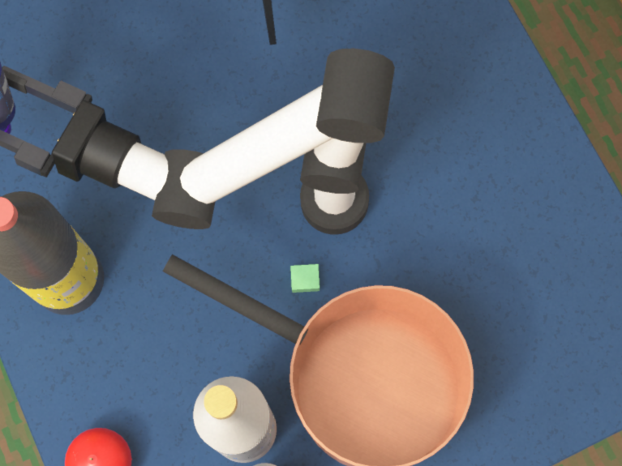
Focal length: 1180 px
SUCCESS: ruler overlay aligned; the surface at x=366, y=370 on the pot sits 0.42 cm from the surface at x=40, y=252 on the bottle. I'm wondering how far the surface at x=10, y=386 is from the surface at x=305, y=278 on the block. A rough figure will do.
roughly 1.13 m
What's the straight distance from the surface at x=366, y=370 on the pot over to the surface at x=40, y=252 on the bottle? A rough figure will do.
Roughly 0.42 m. The 0.42 cm figure must have the wrong number or unit.
